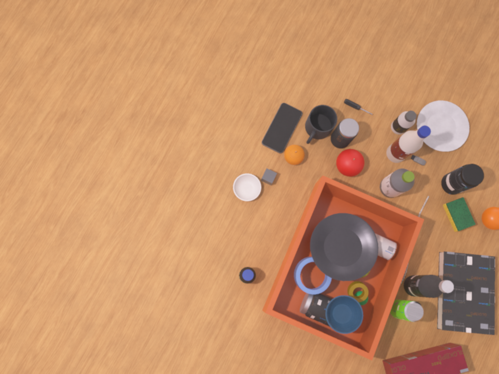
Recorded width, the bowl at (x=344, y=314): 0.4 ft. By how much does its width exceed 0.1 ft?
0.3 ft.
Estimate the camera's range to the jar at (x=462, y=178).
5.8 ft.
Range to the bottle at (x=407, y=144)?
5.7 ft.
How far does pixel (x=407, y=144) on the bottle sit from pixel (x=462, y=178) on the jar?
0.7 ft.
